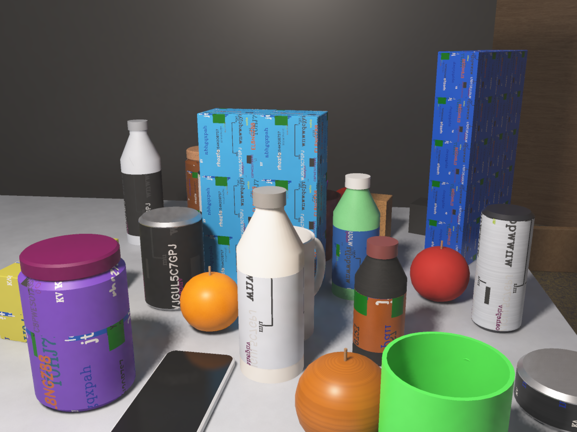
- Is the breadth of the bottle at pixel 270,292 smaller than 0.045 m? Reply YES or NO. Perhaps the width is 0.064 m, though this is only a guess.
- NO.
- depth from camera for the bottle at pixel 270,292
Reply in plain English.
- Seen from the camera, the bottle at pixel 270,292 lies at a depth of 0.506 m.
